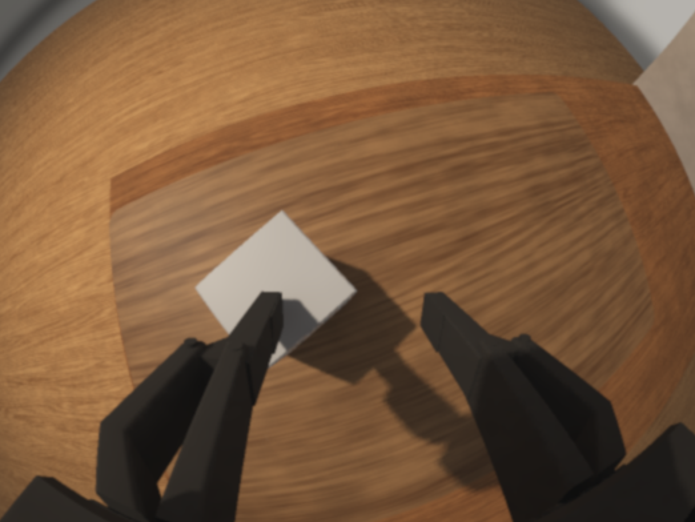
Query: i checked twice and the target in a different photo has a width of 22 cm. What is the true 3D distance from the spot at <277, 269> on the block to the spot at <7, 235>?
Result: 217.3 cm
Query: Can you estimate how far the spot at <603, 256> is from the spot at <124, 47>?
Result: 253.6 cm
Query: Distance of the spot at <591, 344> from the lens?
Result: 22.2 cm
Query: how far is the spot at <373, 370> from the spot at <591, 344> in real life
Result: 24.8 cm
